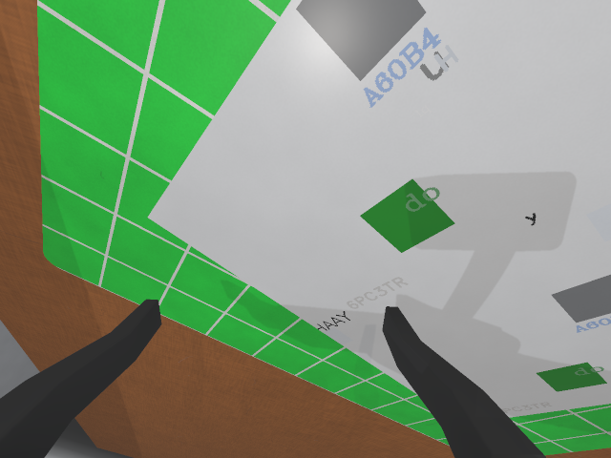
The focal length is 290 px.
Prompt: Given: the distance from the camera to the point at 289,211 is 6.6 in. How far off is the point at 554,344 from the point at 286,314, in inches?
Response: 7.6 in

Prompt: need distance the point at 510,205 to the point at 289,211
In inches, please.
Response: 4.4 in

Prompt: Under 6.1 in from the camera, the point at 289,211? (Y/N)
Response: N

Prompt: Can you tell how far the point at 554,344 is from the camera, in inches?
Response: 8 in

